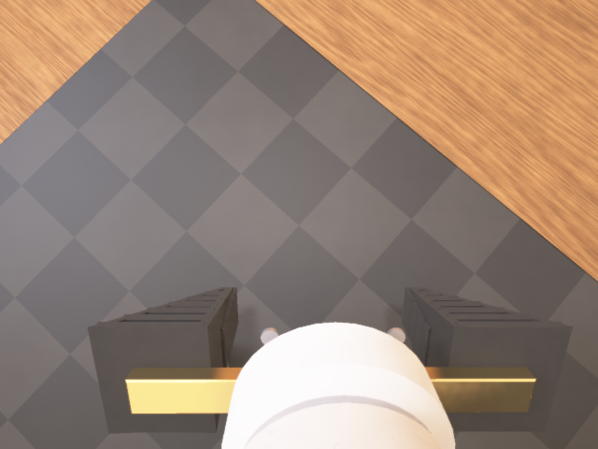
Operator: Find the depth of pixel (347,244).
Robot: About 0.215 meters
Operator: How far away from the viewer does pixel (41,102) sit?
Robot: About 1.021 meters
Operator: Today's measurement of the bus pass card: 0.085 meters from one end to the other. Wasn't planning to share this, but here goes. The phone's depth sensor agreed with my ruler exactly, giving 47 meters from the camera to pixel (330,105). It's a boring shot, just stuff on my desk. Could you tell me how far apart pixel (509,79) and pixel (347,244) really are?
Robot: About 1.03 meters
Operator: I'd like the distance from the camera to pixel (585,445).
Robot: About 0.198 meters
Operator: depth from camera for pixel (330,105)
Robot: I think there's been a mix-up: it looks like 0.227 meters, not 47 meters.
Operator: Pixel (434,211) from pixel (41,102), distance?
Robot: About 1.14 meters
